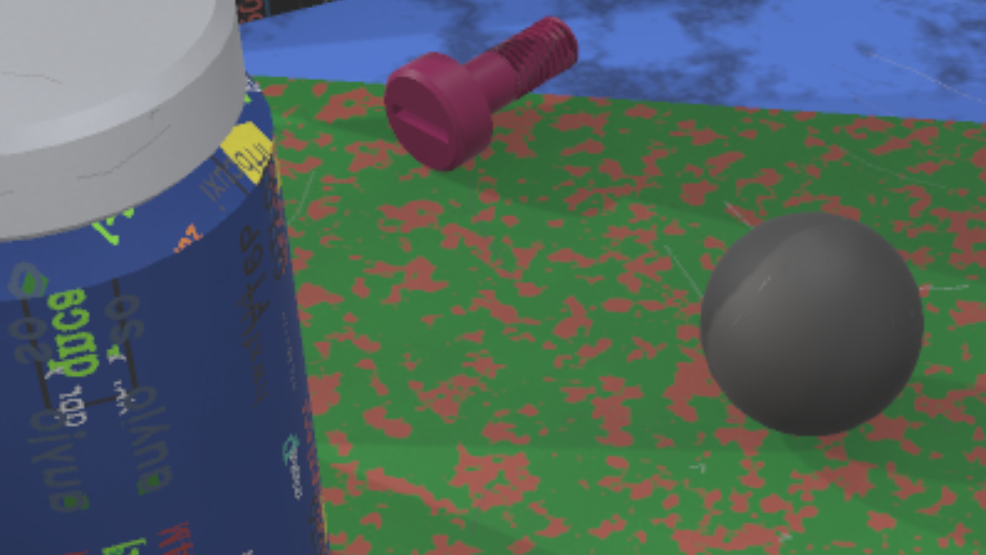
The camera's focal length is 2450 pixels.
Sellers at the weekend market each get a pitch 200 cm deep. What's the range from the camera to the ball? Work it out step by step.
Physical size: about 3.8 cm
Endpoints: (702, 324), (922, 324)
Size in pixels = 922 - 702 = 220 px
Distance = focal length * physical size / size in pixels = 2450 * 3.8 / 220 = 42.3 cm
